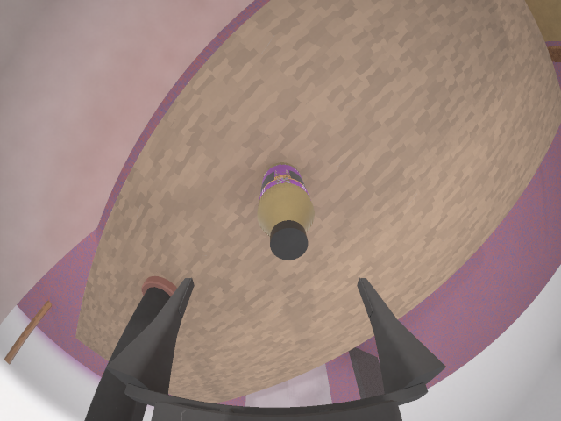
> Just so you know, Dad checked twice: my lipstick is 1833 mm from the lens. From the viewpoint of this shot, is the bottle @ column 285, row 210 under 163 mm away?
No.
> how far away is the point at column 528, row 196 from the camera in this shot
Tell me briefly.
1053 mm.
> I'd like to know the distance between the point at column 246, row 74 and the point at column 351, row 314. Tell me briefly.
Close to 512 mm.
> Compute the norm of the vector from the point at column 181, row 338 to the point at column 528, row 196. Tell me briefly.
Somewhere around 2416 mm.
